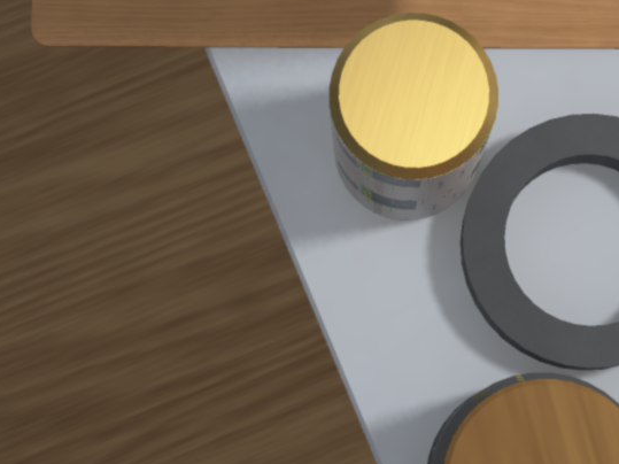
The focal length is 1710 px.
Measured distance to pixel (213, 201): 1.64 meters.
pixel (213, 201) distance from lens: 1.64 meters.
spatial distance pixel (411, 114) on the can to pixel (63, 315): 1.02 meters.
